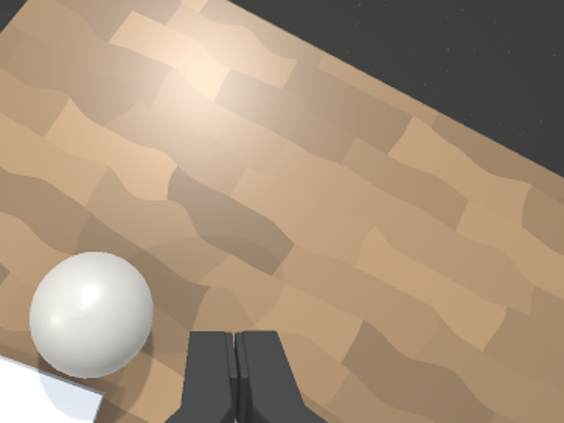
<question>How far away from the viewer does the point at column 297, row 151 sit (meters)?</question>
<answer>0.287 m</answer>
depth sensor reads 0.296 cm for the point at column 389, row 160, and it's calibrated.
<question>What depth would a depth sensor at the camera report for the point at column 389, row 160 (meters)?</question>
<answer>I think there's been a mix-up: it looks like 0.296 m, not 0.296 cm.</answer>
